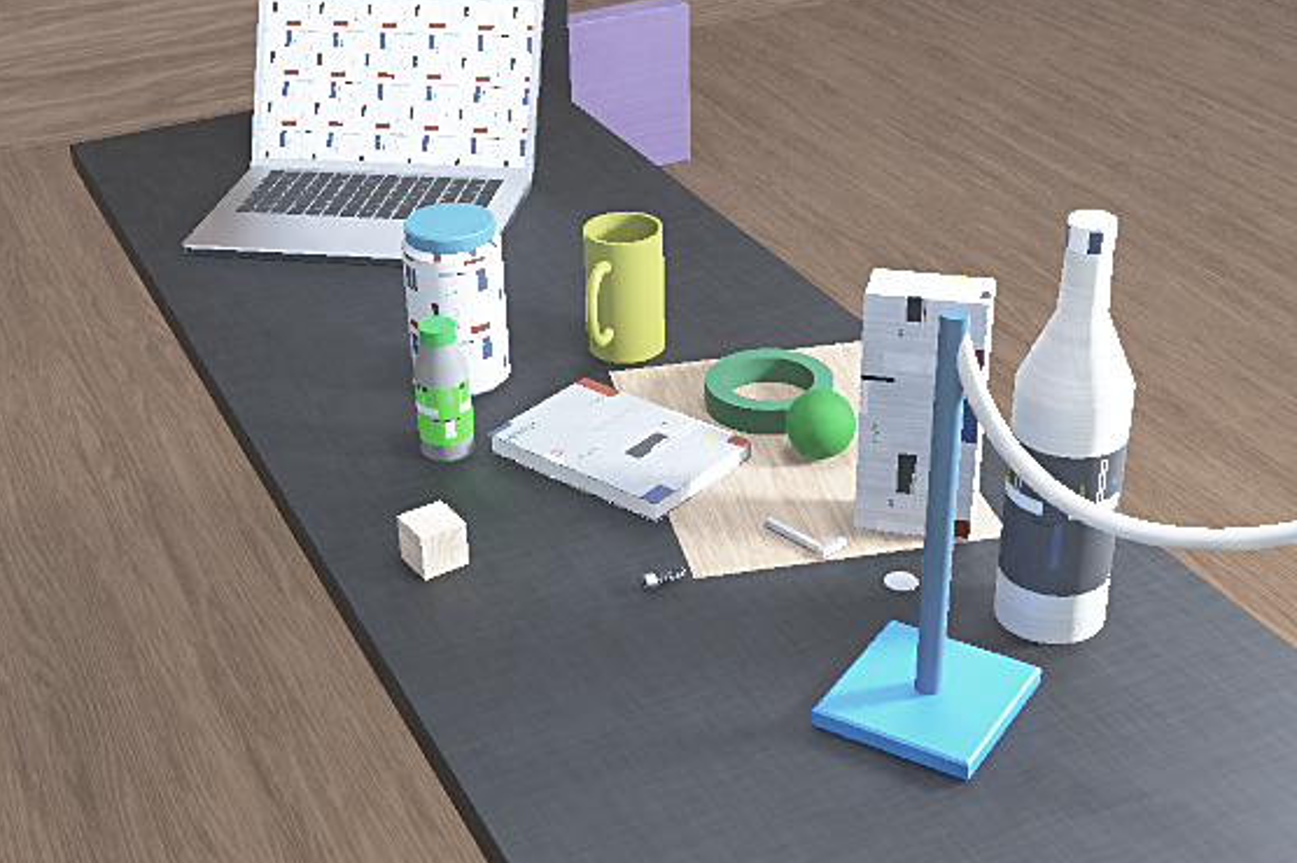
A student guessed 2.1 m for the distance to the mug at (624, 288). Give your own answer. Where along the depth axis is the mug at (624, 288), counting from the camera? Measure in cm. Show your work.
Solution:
True span ≈ 13.4 cm
Edge pixels: (622, 213), (626, 362)
Apparent span = sqrt((626 - 622)^2 + (362 - 213)^2) = 149 px
Focal length ≈ 1900 px
Depth = focal length * true span / apparent span = 1900 * 13.4 / 149 = 170.9 cm
